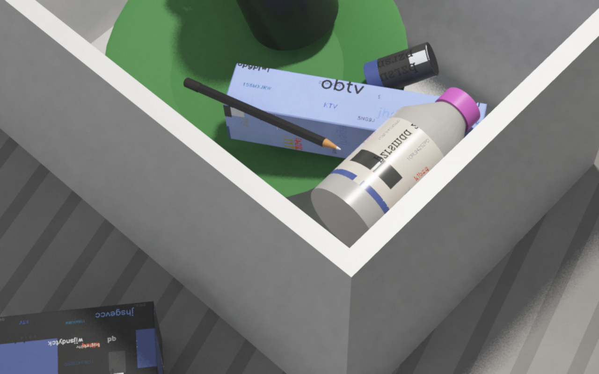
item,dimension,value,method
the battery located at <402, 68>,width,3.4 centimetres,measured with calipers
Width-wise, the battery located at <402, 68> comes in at 3.4 centimetres.
